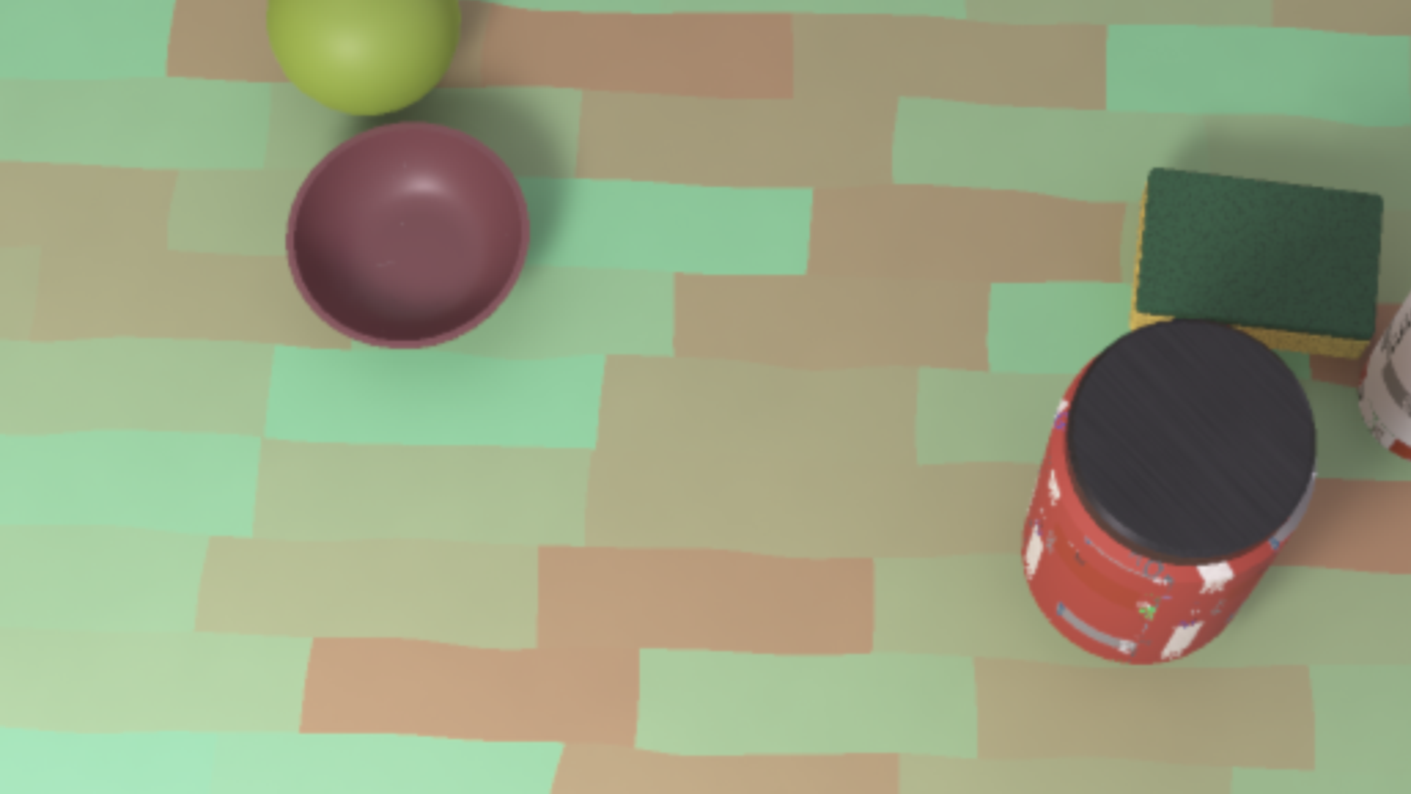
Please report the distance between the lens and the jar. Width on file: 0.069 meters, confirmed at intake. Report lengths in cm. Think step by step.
Physical size ≈ 6.9 cm (from the question)
Edges: (1055, 425), (1274, 557)
Apparent size = √((1274 − 1055)² + (557 − 425)²) = 256 px
Focal length ≈ 2560 px
Depth = focal length × physical size / apparent size = 2560 × 6.9 / 256 = 69.0 cm
